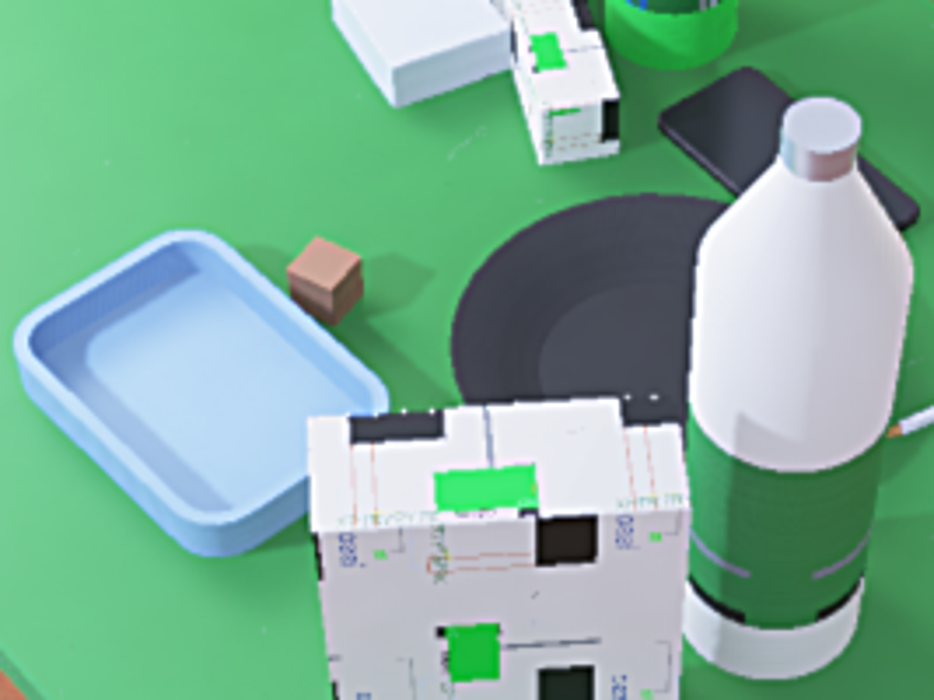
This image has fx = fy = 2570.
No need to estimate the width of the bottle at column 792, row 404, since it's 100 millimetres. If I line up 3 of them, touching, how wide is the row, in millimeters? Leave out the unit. 300
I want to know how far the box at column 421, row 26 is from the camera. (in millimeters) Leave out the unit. 1757
